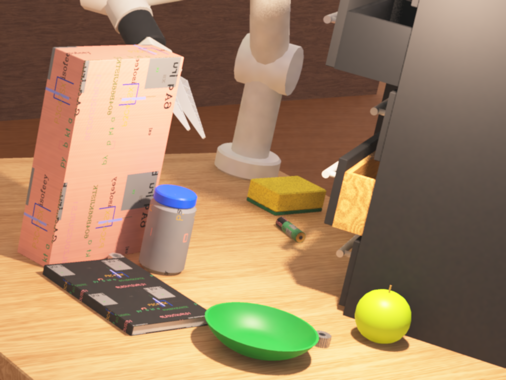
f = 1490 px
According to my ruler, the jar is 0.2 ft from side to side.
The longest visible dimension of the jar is 0.4 ft.
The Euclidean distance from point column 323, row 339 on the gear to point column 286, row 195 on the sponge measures 1.7 ft.
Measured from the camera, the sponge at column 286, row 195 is 7.7 ft away.
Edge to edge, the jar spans 0.2 ft.
